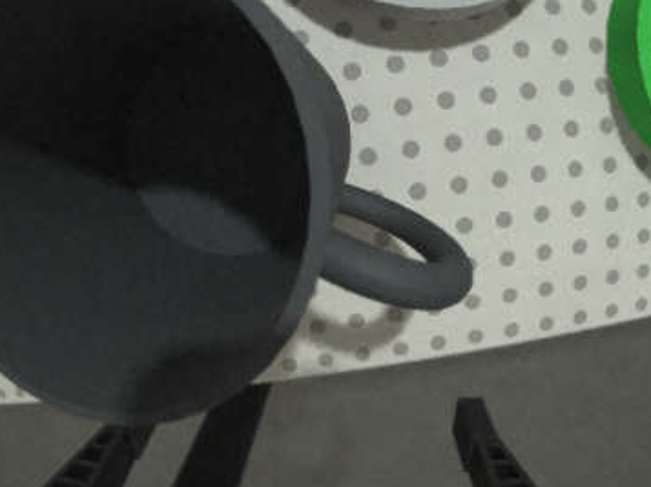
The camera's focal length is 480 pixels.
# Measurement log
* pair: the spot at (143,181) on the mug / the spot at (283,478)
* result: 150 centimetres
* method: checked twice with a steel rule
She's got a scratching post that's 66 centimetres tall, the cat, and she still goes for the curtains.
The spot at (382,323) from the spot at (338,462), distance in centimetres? around 137.2 centimetres
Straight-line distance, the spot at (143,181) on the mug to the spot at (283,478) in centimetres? 150 centimetres
